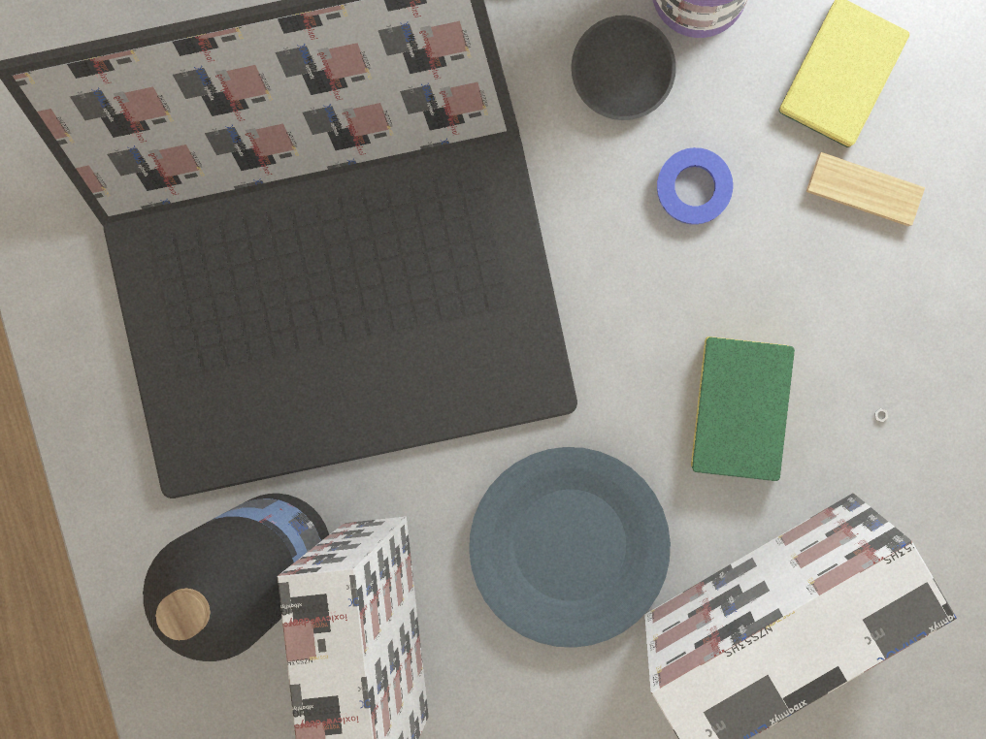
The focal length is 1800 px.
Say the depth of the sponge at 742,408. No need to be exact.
Along the camera's viewing axis, the sponge at 742,408 is 55 in out.

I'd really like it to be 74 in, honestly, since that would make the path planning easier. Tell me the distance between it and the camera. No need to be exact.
Along the camera's viewing axis, the sponge at 742,408 is 55 in out.

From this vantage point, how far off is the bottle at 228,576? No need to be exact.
Seen from the camera, the bottle at 228,576 lies at a depth of 46 in.

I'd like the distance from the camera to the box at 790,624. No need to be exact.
The camera sees the box at 790,624 at a depth of 45 in.

